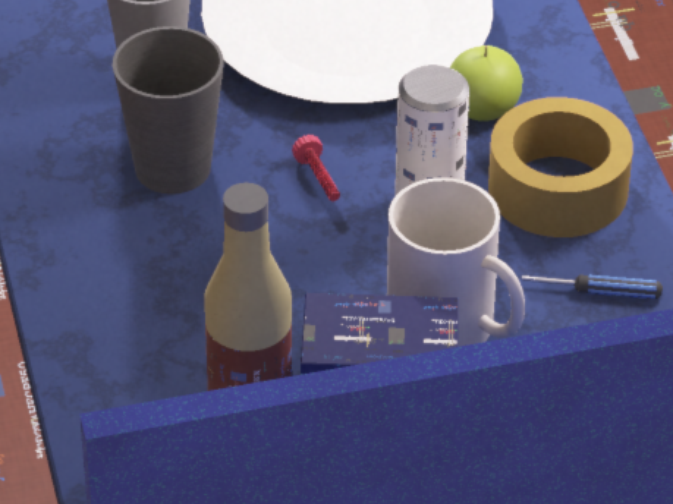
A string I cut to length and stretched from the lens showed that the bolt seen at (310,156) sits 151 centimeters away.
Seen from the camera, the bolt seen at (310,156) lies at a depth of 151 centimeters.
